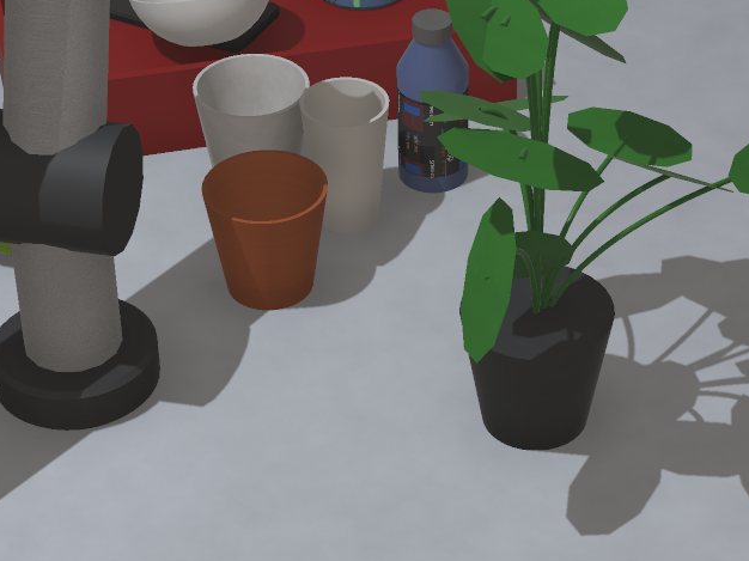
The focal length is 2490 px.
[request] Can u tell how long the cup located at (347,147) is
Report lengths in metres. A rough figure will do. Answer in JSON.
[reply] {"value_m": 0.1}
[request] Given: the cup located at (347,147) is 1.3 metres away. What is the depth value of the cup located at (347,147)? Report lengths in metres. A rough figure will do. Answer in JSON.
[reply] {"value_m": 1.3}
